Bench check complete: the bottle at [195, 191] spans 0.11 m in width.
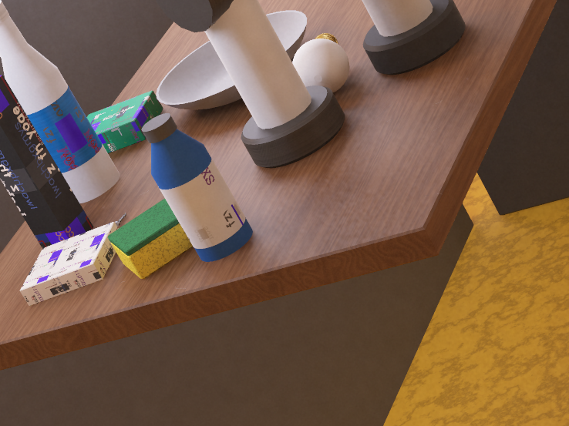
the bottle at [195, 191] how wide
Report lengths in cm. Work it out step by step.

Actual span = 11.0 cm, as given
No estimate is needed, so the answer is 11.0 cm.
